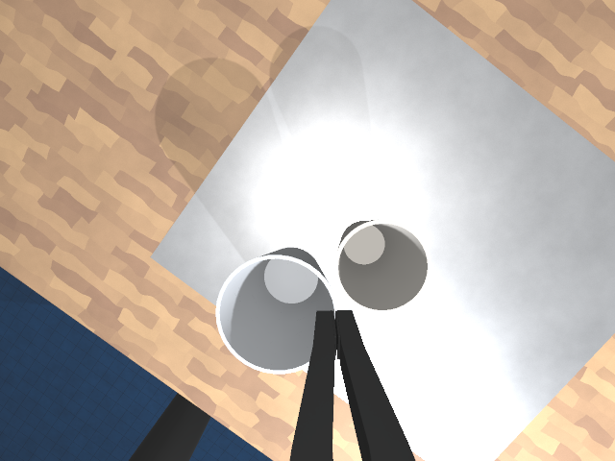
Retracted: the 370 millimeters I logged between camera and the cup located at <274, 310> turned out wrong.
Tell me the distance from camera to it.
329 millimeters
